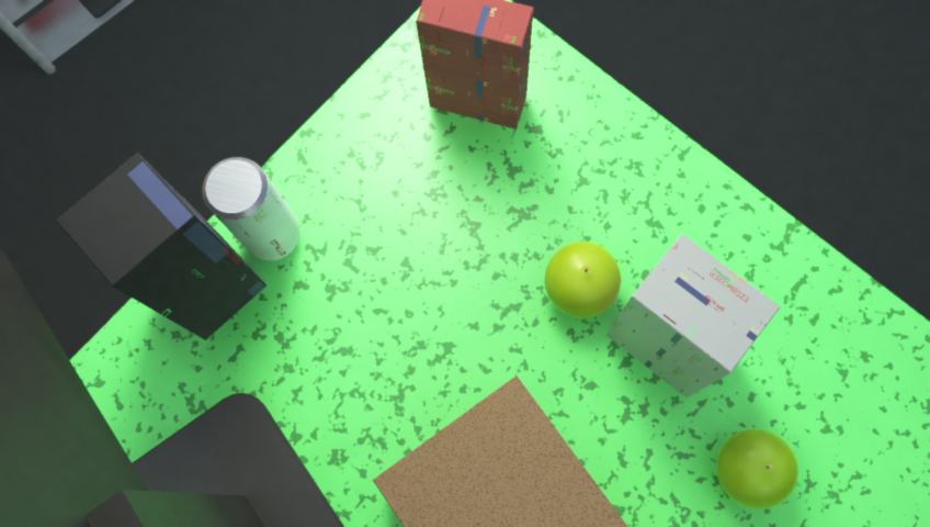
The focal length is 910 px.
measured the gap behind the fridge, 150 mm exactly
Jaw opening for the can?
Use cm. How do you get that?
Distance from the camera ~ 74.0 cm
Edges: (229, 231), (275, 188)
Apparent span = sqrt((275 - 229)**2 + (231 - 188)**2) = 63 px
Physical span = distance from the camera * apparent span / focal length = 74.0 * 63 / 910 = 5.1 cm
